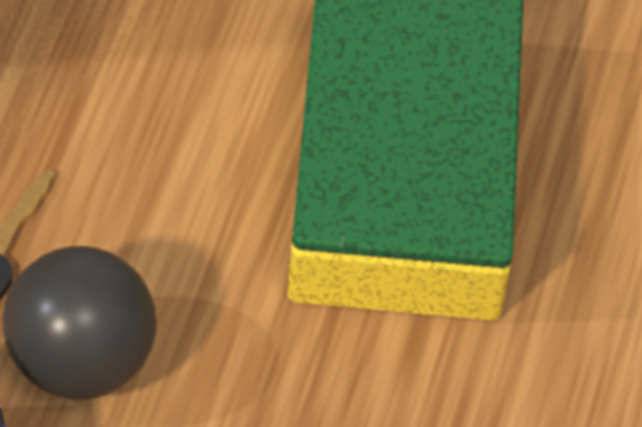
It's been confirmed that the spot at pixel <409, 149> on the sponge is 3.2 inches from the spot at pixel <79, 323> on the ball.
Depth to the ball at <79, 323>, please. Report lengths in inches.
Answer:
21.8 inches.
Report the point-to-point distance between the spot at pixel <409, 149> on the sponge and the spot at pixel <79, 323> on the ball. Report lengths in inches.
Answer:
It's 3.2 inches.
